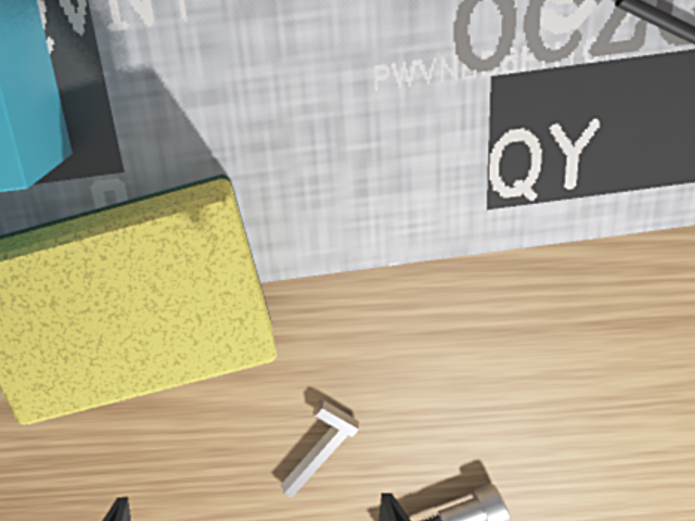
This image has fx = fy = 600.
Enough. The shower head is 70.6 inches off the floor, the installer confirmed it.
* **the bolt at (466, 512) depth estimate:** 10 inches
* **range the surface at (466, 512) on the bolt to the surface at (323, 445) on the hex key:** 2.7 inches
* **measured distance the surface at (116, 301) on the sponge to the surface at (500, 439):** 6.7 inches
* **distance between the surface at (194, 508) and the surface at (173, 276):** 4.8 inches
